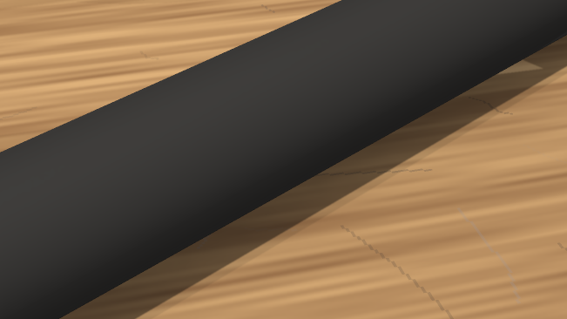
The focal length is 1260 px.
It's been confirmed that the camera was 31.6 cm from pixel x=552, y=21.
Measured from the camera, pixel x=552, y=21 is 31.6 cm away.
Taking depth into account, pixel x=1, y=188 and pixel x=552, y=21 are 15.5 cm apart.
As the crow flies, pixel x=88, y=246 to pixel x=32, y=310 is 1.5 cm.
